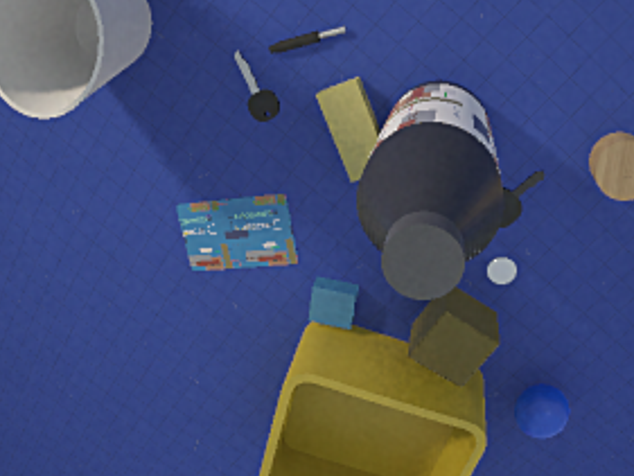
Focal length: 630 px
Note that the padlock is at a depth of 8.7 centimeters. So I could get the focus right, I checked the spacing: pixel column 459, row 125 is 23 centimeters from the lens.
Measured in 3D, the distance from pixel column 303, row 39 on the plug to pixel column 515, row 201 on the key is 14 centimeters.
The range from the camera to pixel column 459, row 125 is 23 centimeters.
